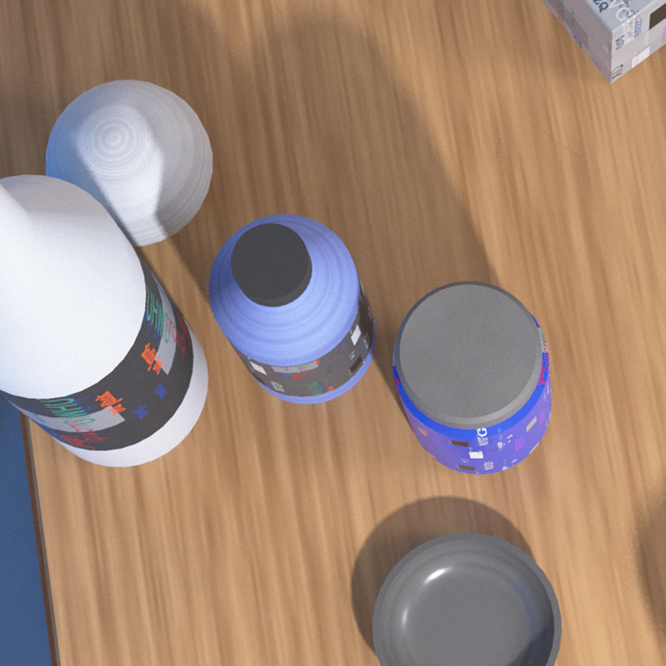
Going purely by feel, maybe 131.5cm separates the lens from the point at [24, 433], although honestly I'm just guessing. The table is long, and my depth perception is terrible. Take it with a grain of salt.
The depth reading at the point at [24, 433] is 176.7cm.
